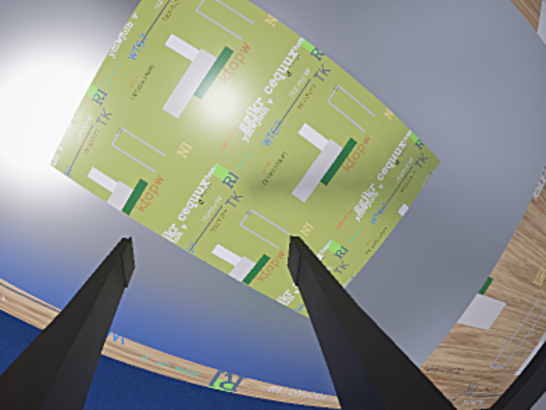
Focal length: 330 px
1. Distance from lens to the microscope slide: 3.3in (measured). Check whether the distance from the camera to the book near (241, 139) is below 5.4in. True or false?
false
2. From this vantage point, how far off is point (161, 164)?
about 8in
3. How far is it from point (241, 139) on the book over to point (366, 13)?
about 5.1in
